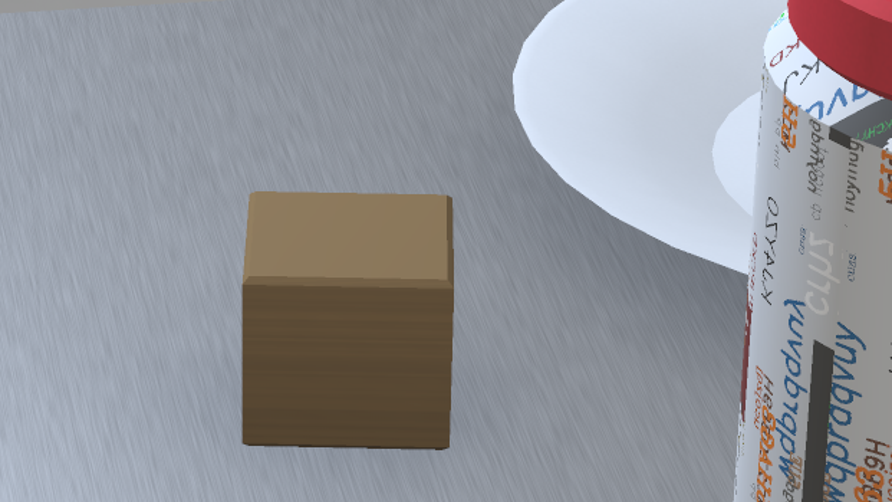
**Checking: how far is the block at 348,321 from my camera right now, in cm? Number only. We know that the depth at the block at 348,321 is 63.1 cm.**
63.1

